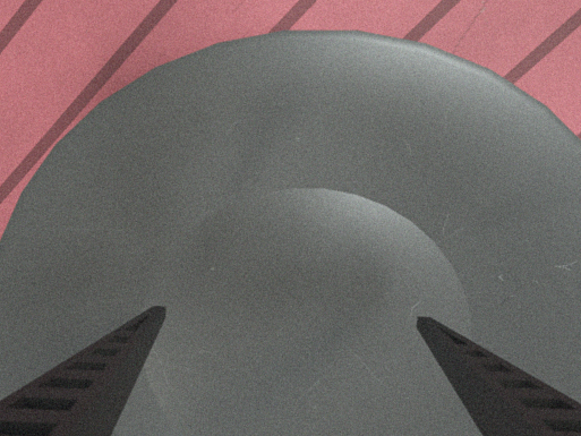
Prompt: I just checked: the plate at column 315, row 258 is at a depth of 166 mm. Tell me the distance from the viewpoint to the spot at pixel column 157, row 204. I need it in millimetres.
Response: 152 mm

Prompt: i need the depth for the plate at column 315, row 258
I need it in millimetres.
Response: 166 mm

